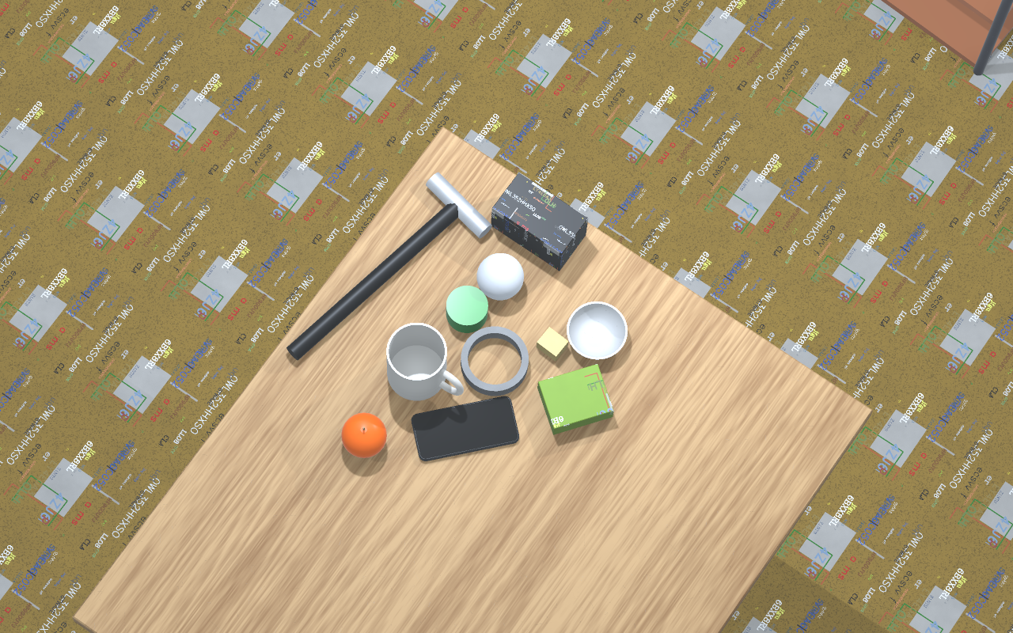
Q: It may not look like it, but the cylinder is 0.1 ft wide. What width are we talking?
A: 0.1 ft.
